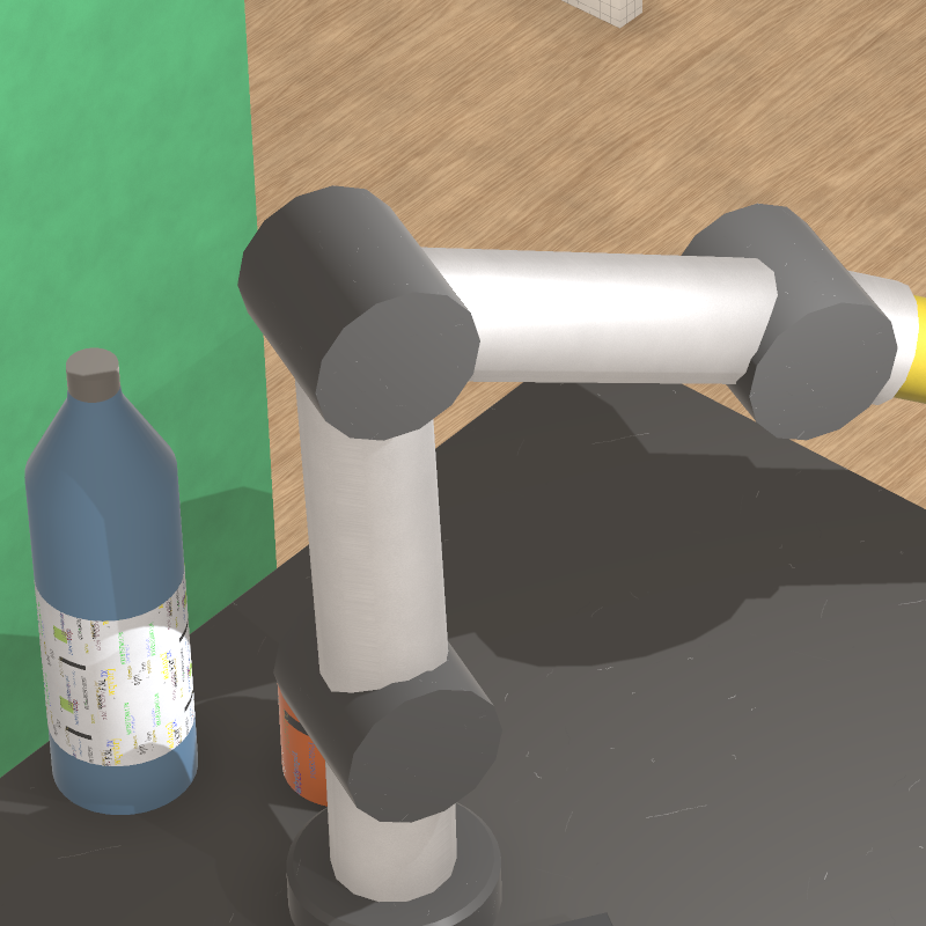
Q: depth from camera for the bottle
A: Close to 3.2 m.
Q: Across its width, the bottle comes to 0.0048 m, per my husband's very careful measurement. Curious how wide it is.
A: Roughly 0.09 m. The 0.0048 m figure must have the wrong number or unit.
